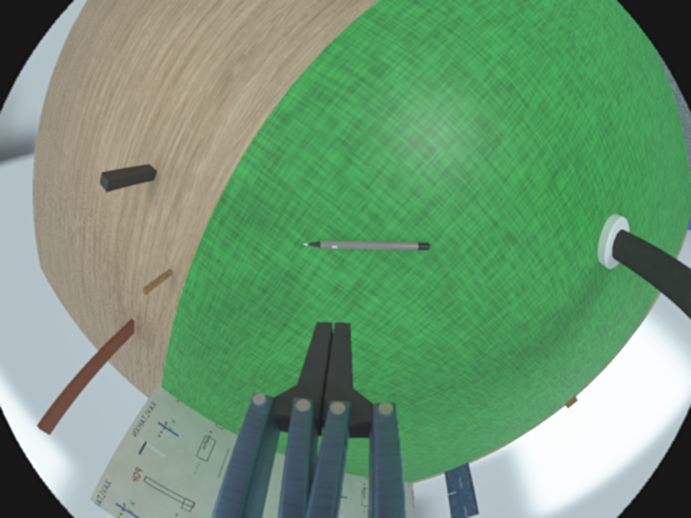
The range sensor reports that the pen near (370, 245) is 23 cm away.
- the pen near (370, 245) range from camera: 23 cm
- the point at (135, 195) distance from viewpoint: 109.6 cm
